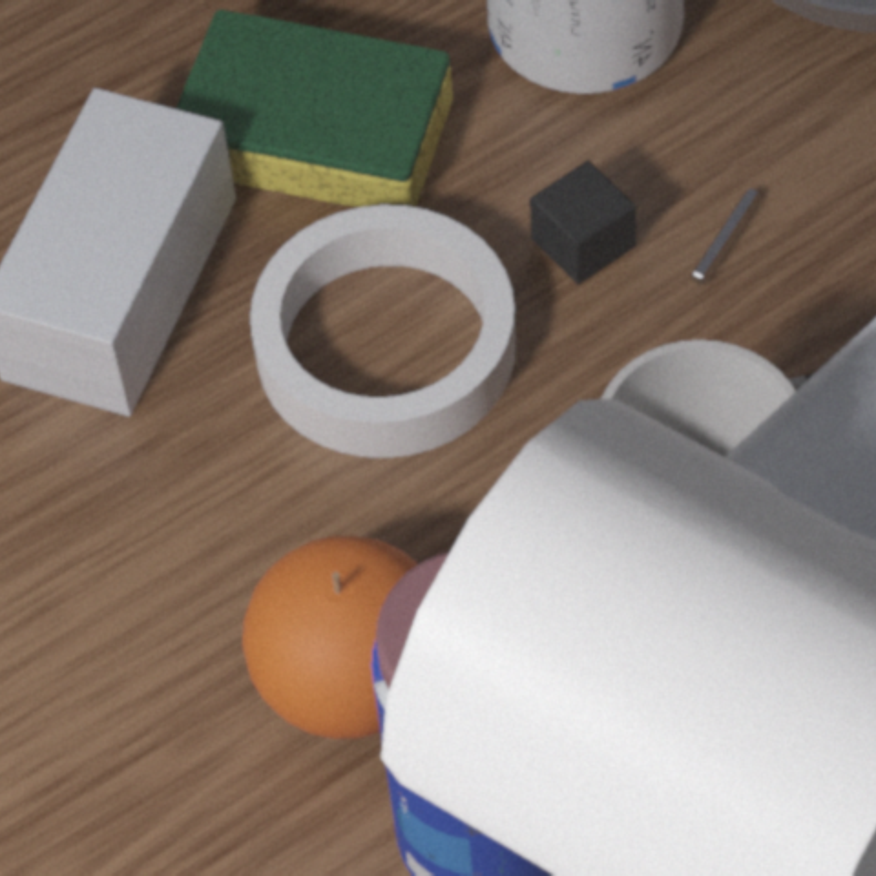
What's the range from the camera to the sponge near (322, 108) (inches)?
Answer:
About 47 inches.
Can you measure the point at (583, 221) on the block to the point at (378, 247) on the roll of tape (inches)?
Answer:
Around 3 inches.
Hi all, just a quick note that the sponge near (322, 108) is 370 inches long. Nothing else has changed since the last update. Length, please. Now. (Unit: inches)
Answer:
It looks closer to 4 inches, so I'd double-check that 370 inches.
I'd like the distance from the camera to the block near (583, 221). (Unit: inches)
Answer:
Around 46 inches.
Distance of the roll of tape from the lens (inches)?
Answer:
Roughly 47 inches from the viewpoint.
